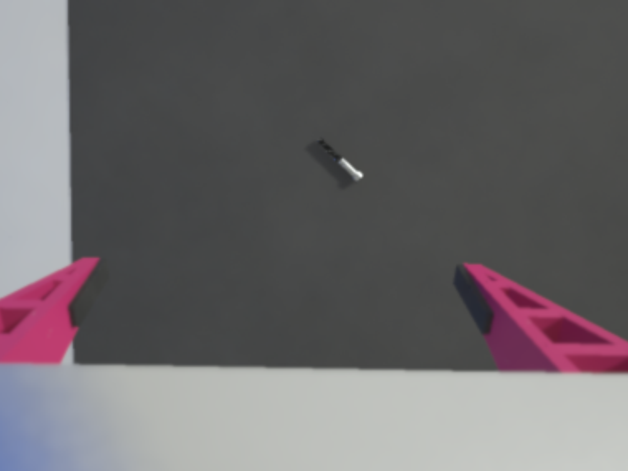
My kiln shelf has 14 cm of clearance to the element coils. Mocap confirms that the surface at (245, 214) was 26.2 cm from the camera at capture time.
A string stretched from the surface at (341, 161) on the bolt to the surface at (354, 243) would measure 4.1 cm.
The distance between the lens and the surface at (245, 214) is 26.2 cm.
